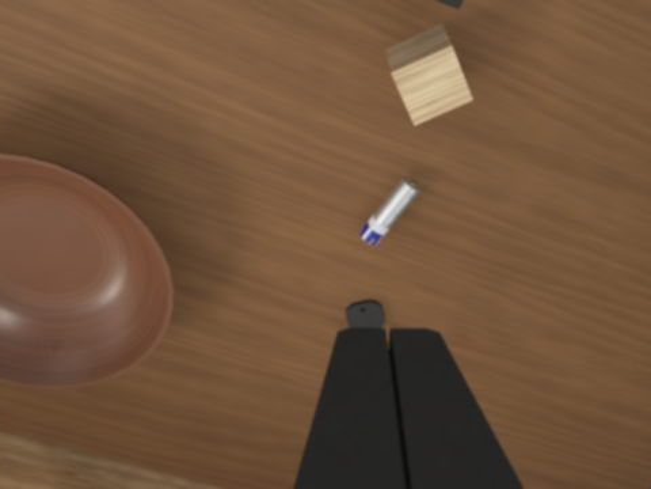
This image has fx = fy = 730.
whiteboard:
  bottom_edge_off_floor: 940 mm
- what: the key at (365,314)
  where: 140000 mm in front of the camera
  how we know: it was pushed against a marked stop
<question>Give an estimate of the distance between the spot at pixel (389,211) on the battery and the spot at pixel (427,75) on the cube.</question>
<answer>Somewhere around 104 mm.</answer>
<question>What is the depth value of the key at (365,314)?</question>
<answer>It looks closer to 538 mm, so I'd double-check that 140000 mm.</answer>
